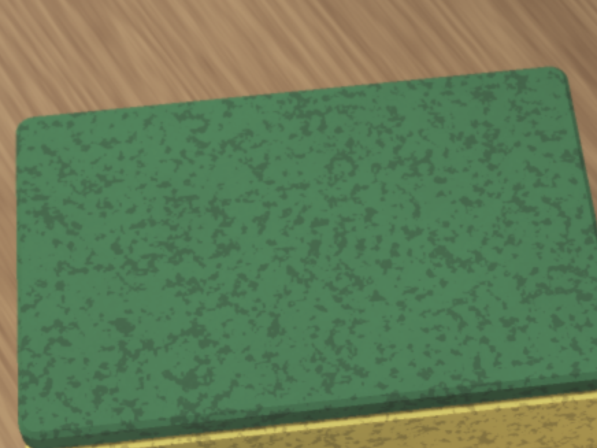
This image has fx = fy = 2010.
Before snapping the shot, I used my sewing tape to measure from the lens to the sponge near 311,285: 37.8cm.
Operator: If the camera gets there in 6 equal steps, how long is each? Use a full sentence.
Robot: It works out to 6.3cm.
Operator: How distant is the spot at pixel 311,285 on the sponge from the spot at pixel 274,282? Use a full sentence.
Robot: The direct distance between the spot at pixel 311,285 on the sponge and the spot at pixel 274,282 works out to 0.7cm.
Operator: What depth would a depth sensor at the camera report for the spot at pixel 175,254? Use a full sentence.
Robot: The distance from the camera to the spot at pixel 175,254 is 38.3cm.
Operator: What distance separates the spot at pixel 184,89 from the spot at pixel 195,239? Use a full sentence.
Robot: A string stretched from the spot at pixel 184,89 to the spot at pixel 195,239 would measure 6.8cm.
